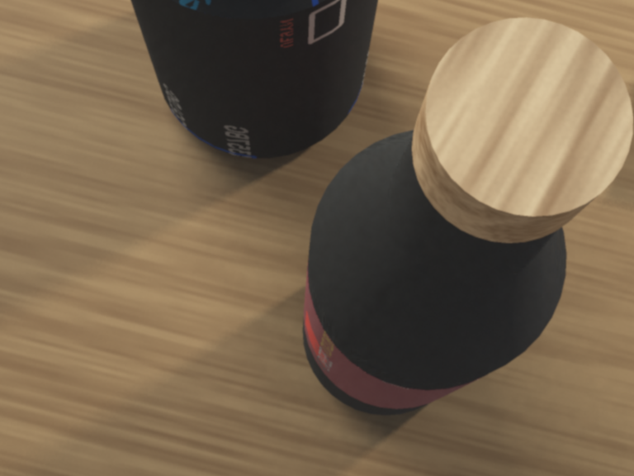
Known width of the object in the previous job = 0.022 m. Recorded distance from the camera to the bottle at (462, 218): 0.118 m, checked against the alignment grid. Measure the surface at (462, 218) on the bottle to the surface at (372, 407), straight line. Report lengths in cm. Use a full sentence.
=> The direct distance between the surface at (462, 218) on the bottle and the surface at (372, 407) works out to 14.7 cm.
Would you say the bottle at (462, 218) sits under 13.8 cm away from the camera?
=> Yes.
